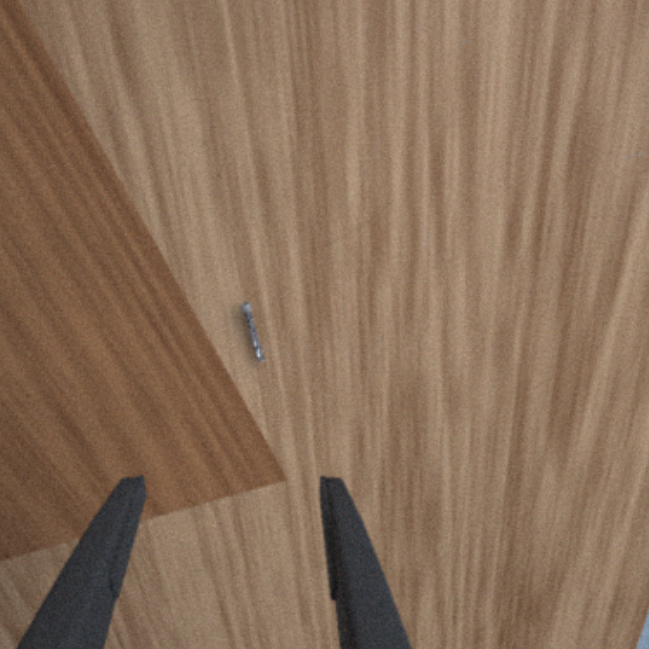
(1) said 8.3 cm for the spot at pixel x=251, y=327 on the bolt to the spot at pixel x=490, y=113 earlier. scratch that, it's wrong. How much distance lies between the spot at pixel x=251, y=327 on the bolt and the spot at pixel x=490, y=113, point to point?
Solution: ~11 cm
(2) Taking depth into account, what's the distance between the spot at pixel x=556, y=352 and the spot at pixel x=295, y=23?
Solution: ~15.4 cm
